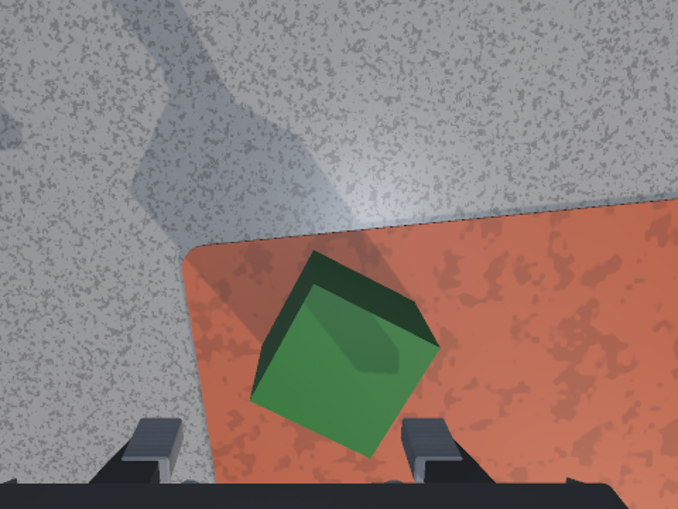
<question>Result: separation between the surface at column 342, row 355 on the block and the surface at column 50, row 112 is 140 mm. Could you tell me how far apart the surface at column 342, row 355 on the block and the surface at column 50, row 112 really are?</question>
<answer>140 mm</answer>
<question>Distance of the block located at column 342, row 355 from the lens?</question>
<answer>Roughly 173 mm</answer>
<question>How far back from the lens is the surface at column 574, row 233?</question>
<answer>Roughly 214 mm</answer>
